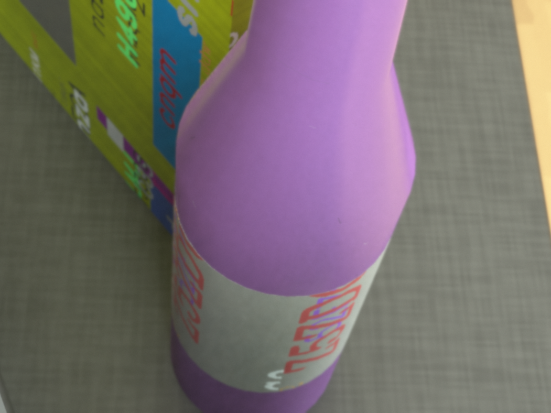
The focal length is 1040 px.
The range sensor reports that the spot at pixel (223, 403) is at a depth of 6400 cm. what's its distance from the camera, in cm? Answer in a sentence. 6400 cm can't be right. It looks like about 34.7 cm.
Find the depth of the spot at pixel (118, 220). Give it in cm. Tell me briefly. Looks like 39.9 cm.
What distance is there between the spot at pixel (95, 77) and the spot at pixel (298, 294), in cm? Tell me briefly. roughly 14.2 cm
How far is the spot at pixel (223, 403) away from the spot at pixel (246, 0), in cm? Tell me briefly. Roughly 14.8 cm in a straight line.
